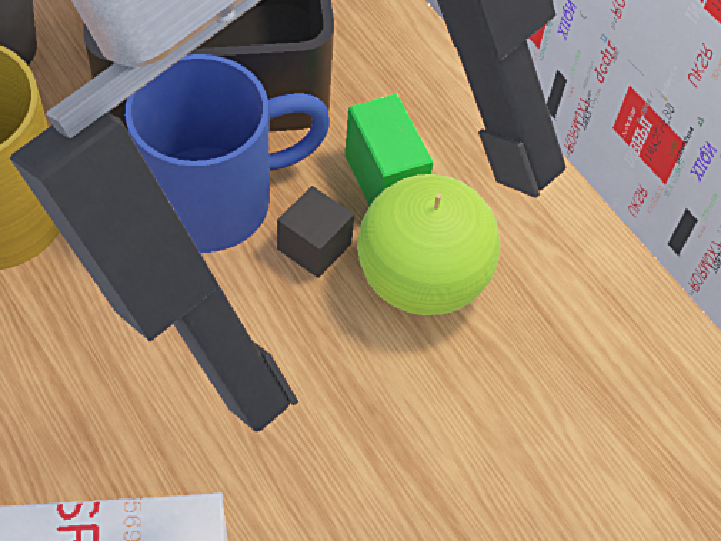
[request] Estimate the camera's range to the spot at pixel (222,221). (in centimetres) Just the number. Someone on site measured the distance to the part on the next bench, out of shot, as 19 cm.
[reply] 62.5
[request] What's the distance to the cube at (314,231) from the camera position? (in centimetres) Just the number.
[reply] 62.3
